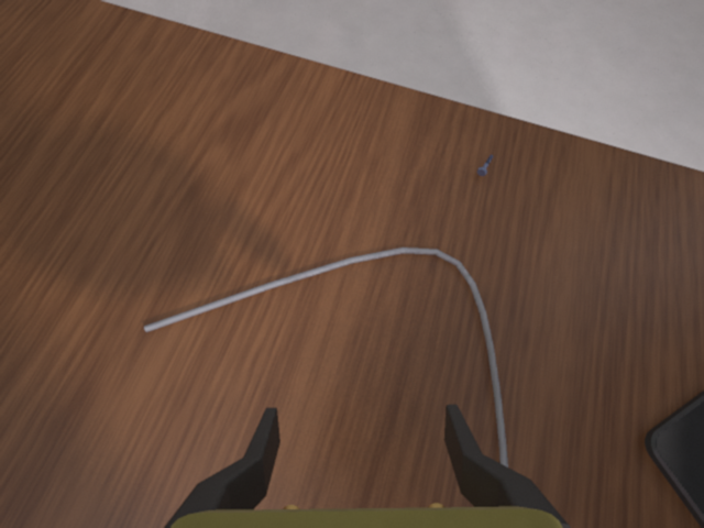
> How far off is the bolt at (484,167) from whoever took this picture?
Roughly 11.7 in from the viewpoint.
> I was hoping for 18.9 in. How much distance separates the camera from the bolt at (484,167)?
Roughly 11.7 in.
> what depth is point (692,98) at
Around 46.9 in.
